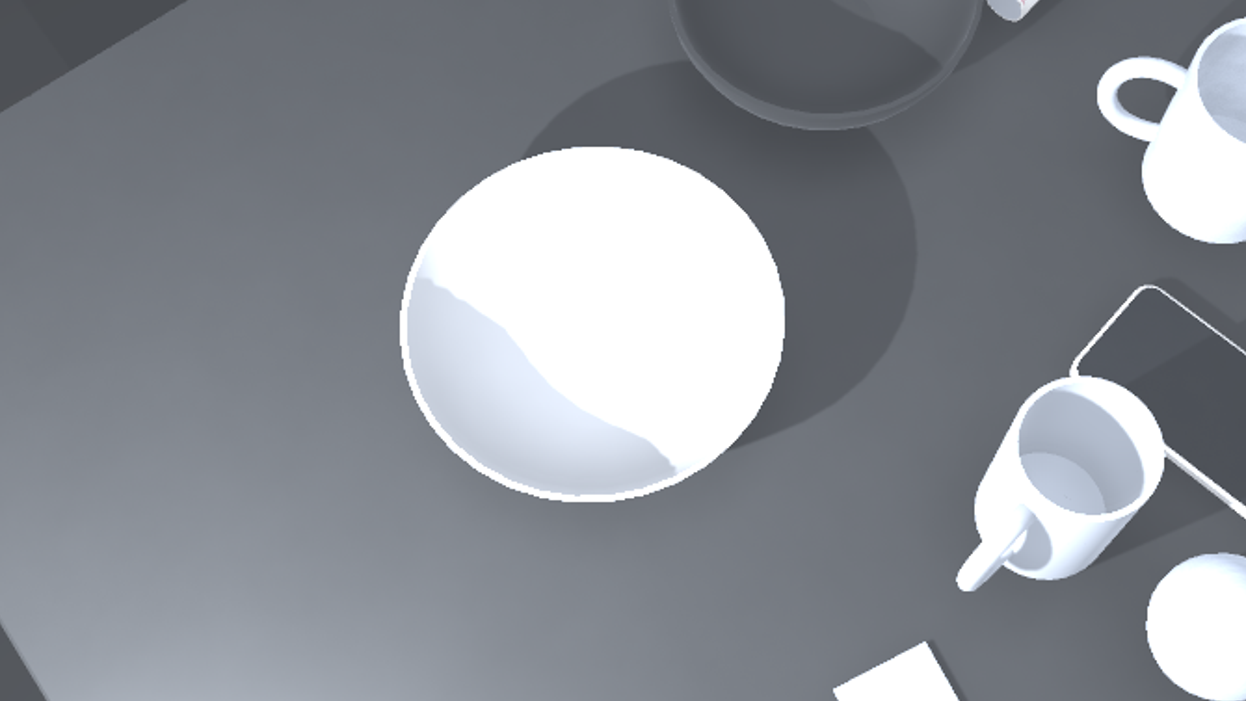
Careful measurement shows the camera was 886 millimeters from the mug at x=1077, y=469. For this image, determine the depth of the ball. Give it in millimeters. 788
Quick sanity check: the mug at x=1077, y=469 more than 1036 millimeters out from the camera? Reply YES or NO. NO
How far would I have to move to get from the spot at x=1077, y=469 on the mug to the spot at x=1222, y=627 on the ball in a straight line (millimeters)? 127
